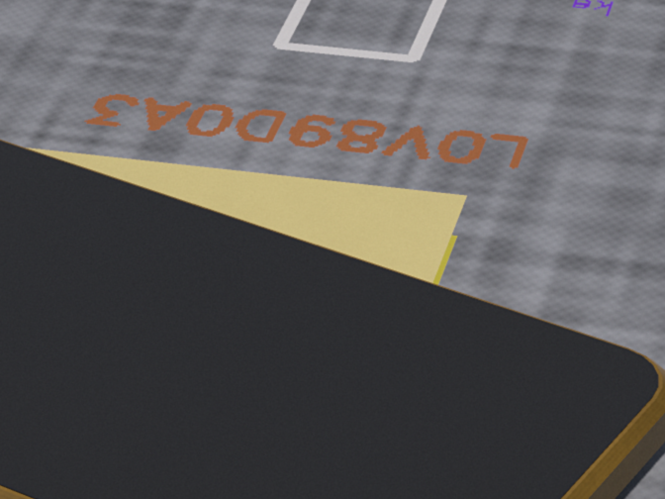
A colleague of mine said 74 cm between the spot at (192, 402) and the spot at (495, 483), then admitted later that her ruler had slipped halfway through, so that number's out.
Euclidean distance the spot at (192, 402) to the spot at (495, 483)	4 cm.
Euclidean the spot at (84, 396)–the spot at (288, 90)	9 cm.
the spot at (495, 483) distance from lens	38 cm.
